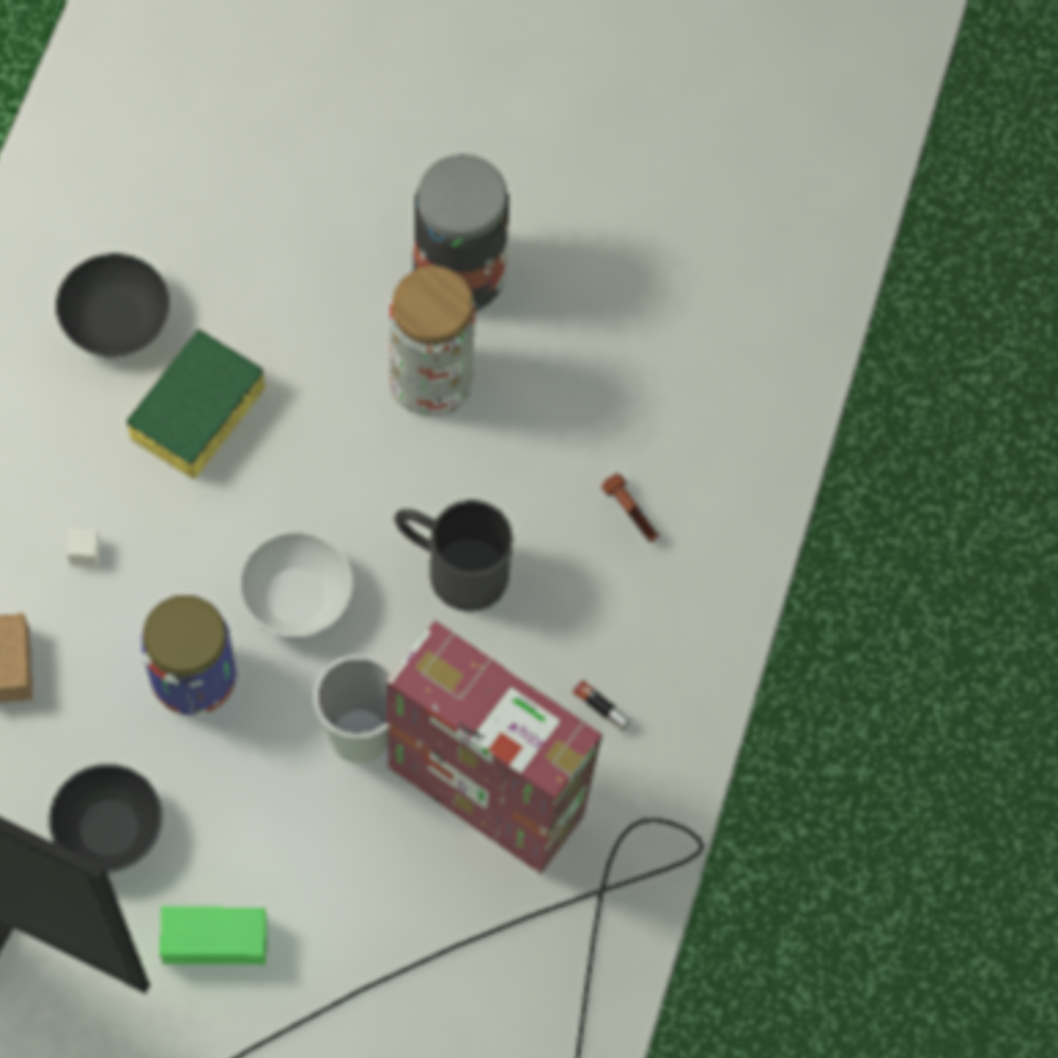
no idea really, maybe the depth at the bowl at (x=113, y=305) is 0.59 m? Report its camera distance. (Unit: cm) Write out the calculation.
True size ≈ 9.4 cm
Edge pixels: (56, 304), (168, 304)
Size in pixels = 168 - 56 = 112 px
Focal length ≈ 2630 px
Distance from the camera = focal length × true size / size in pixels = 2630 × 9.4 / 112 = 220.7 cm
